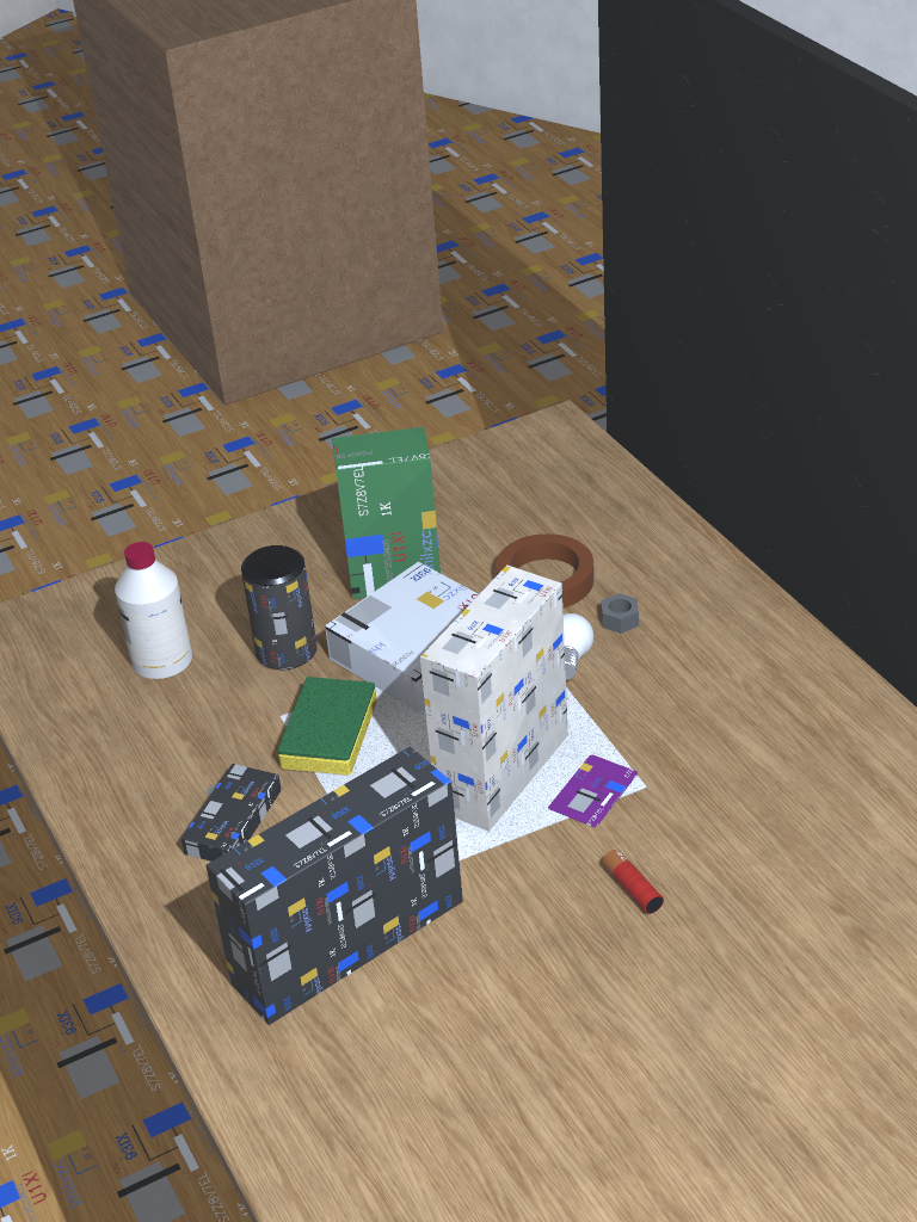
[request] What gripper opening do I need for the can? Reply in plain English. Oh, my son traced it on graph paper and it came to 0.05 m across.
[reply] It's 0.05 m, as stated.
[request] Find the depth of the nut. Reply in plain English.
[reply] That's 1.62 m.
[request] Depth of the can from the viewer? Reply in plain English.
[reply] That's 1.54 m.
